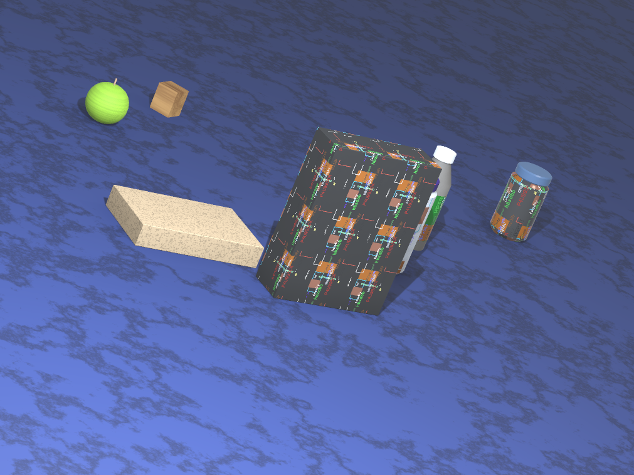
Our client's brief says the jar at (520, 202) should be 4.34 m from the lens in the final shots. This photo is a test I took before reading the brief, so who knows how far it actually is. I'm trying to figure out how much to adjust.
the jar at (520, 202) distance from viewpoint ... 3.74 m
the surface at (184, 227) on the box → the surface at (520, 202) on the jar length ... 0.73 m
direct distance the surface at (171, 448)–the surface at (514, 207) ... 1.21 m
